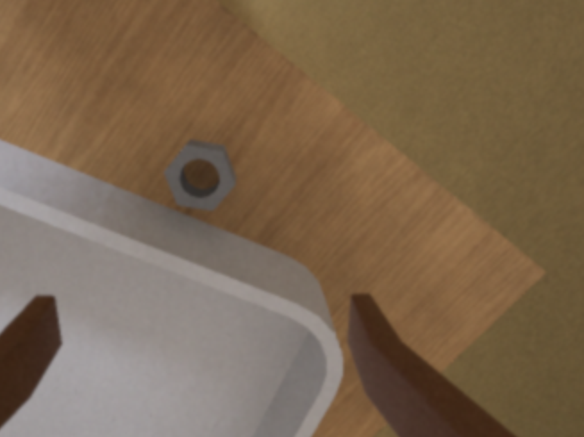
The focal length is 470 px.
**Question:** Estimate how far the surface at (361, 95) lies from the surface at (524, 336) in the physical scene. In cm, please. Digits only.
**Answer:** 62.6

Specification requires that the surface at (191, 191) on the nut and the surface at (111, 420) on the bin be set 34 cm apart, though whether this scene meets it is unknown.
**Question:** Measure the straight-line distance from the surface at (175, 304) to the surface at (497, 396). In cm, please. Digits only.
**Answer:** 103.5

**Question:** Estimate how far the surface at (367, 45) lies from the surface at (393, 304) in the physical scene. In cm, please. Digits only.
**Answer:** 65

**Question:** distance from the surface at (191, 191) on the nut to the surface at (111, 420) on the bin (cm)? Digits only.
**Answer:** 16.5

